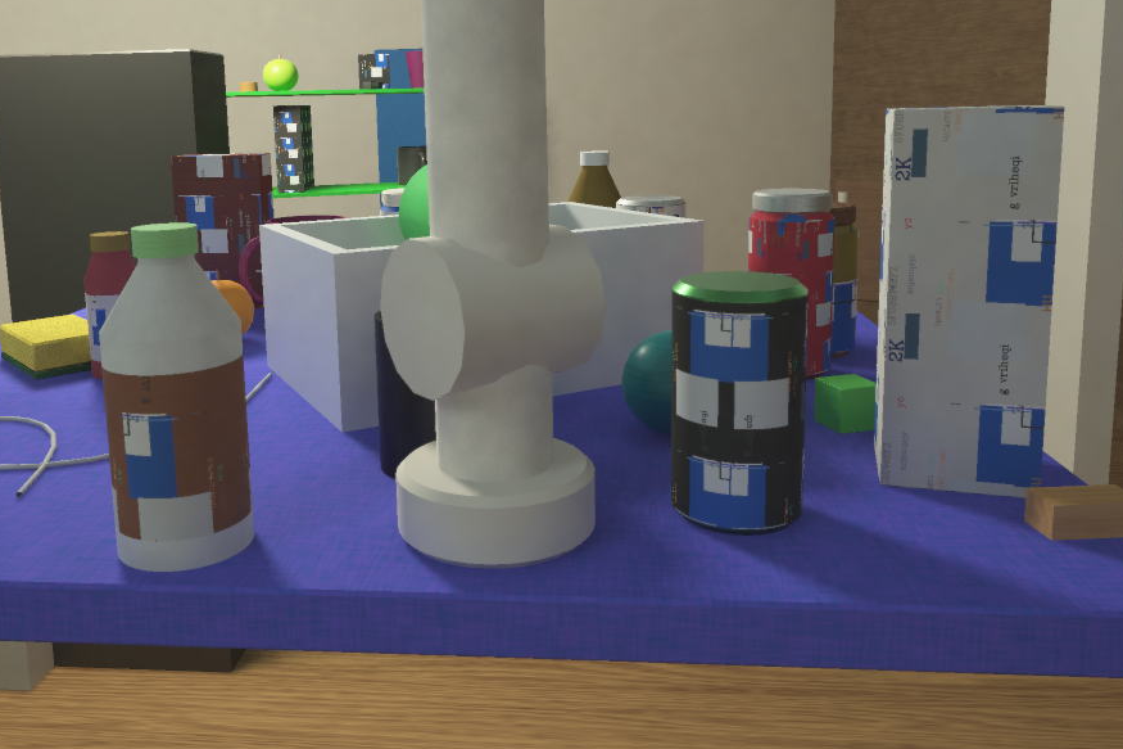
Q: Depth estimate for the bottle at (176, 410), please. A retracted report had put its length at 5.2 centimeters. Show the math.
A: Physical span ≈ 16.2 cm
Edge pixels: (162, 223), (187, 568)
Span in the image = √((187 - 162)² + (568 - 223)²) = 346 px
Focal length ≈ 990 px
Depth = focal length · physical span / span in the image = 990 · 16.2 / 346 = 46.4 cm
